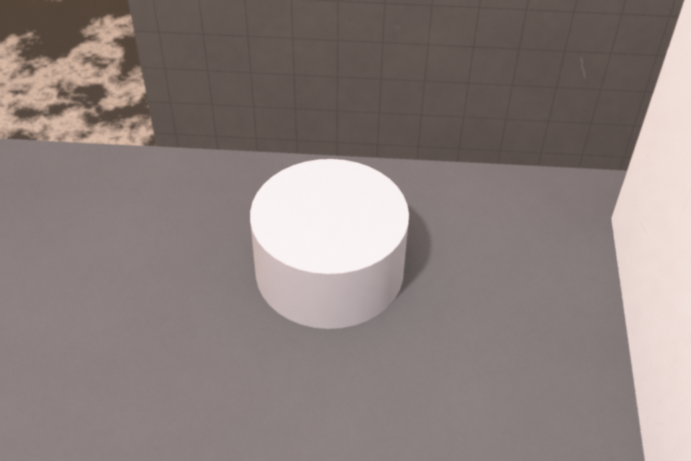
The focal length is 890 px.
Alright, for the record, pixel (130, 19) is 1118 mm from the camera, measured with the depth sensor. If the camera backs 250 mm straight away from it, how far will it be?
1368 mm

